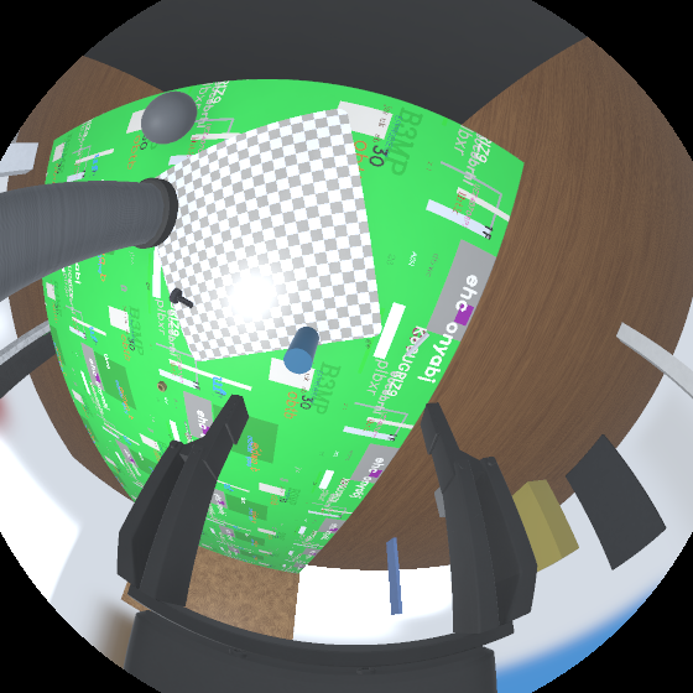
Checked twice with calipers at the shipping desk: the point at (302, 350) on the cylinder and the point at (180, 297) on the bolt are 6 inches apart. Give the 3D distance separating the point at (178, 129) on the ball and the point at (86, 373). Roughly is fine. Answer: It comes to 19 inches.
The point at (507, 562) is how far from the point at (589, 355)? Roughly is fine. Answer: It comes to 65 inches.
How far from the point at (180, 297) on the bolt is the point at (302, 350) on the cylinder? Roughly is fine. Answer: I'll go with the given 6 inches.
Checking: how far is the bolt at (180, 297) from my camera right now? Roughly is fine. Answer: That's 8 inches.
